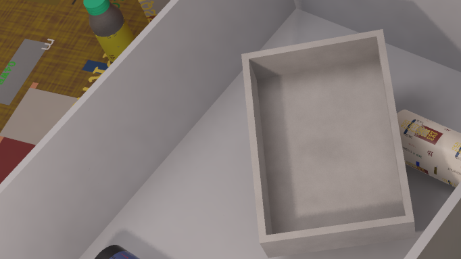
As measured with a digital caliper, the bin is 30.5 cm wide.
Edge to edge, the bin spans 30.5 cm.
